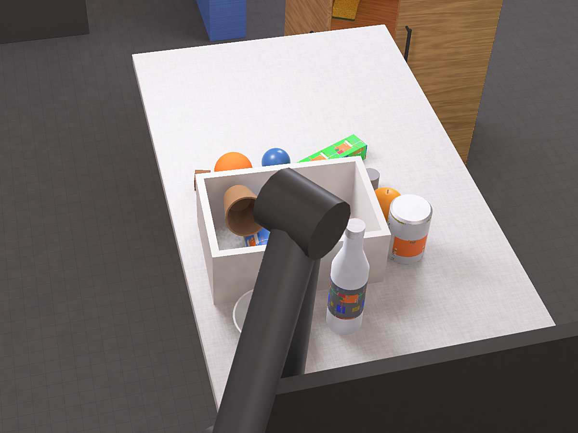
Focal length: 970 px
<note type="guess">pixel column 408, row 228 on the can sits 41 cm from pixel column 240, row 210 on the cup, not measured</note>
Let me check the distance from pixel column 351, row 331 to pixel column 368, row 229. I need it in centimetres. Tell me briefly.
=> Estimated: 20 cm.
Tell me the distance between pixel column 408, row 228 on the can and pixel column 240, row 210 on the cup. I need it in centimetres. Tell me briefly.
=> Roughly 30 cm.
